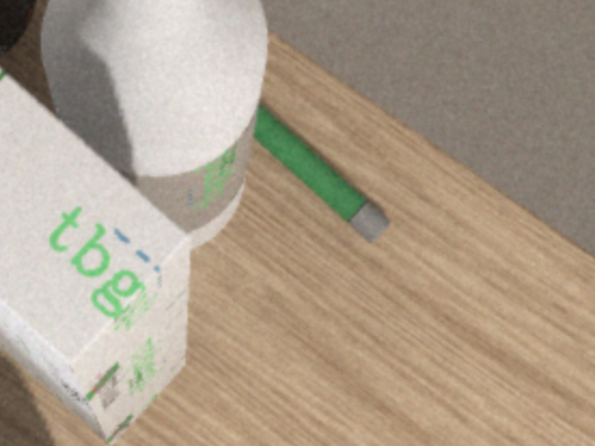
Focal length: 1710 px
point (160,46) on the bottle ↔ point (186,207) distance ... 14.5 cm
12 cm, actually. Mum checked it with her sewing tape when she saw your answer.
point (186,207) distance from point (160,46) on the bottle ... 12 cm
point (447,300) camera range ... 62.3 cm
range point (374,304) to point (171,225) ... 24.8 cm
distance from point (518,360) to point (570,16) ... 67.2 cm
